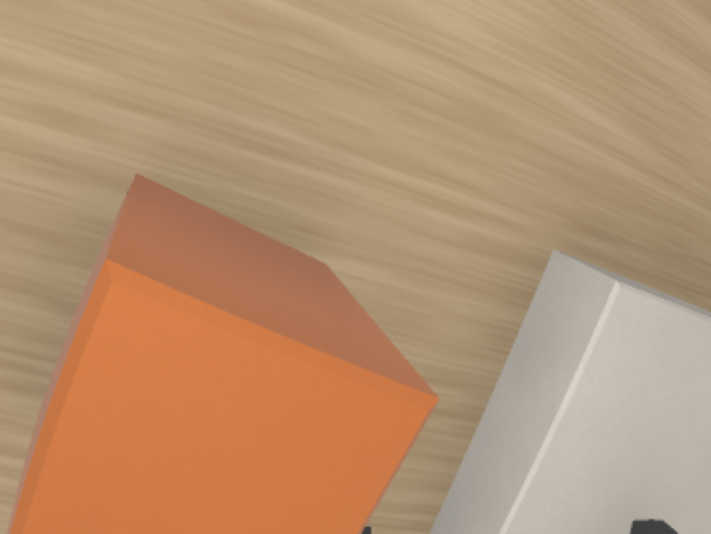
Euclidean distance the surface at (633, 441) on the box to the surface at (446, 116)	2.8 inches
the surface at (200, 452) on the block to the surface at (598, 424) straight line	3.2 inches
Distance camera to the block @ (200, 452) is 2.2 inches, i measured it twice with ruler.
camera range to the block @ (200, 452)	2.2 inches
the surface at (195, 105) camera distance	3.7 inches
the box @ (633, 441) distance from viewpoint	4.3 inches
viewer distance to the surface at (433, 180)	4.3 inches
